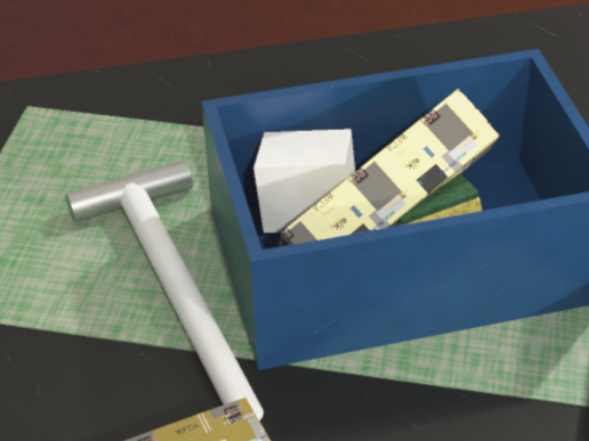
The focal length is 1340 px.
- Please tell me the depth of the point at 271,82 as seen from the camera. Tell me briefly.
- Approximately 134.8 cm.
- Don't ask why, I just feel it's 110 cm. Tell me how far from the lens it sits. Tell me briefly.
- 134.8 cm from the camera.
